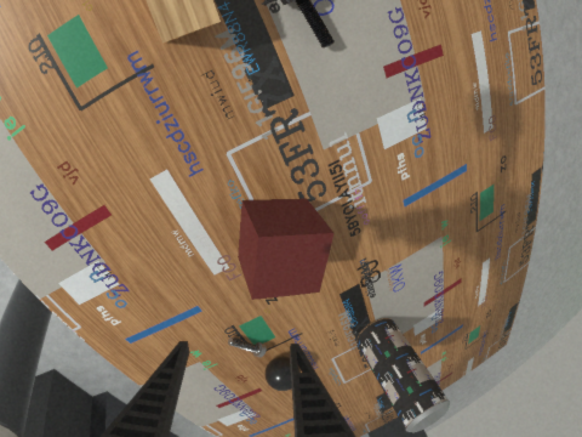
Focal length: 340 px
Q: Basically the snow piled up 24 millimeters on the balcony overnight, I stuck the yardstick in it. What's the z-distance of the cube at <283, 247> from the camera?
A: 221 millimeters
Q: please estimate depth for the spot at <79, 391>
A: 1358 millimeters
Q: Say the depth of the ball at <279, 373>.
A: 332 millimeters
